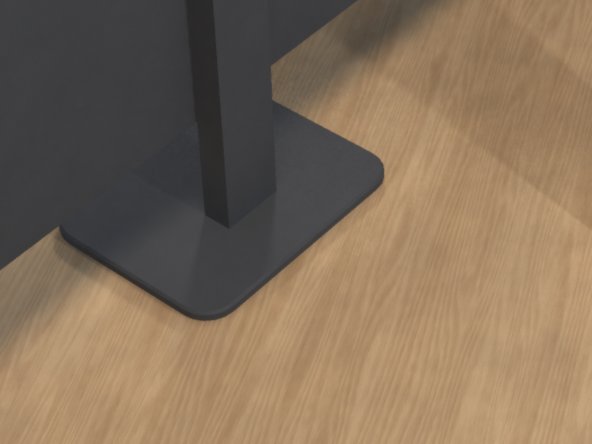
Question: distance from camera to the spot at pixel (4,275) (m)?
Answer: 1.37 m, roughly.

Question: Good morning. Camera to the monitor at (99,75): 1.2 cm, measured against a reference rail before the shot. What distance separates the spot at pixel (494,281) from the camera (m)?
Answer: Approximately 1.35 m.

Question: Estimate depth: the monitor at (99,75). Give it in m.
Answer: That 1.2 cm doesn't fit this picture. I'd estimate 1.22 m.

